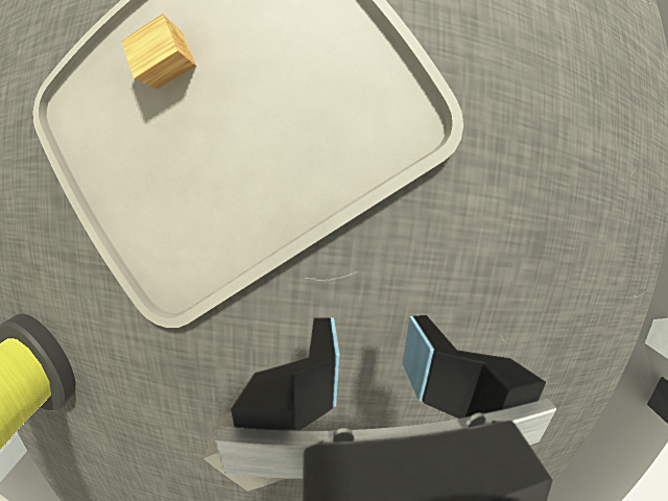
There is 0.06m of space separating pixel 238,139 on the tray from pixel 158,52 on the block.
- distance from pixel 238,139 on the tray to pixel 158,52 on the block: 0.06m
